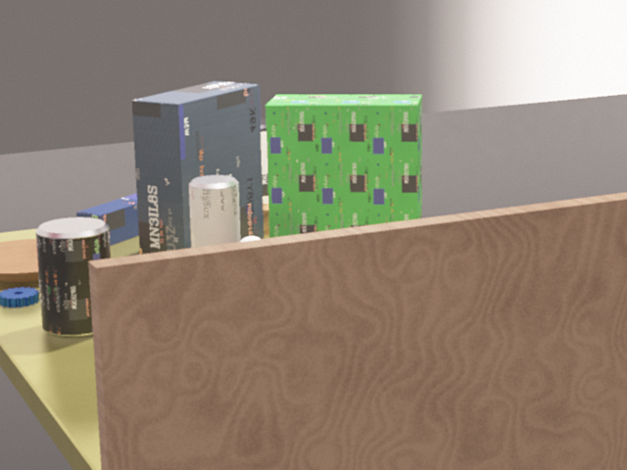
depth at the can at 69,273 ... 1450 millimetres.
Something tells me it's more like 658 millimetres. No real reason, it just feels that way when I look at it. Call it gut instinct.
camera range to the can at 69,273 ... 1450 millimetres.
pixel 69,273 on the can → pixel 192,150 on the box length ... 275 millimetres.
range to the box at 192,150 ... 1665 millimetres.
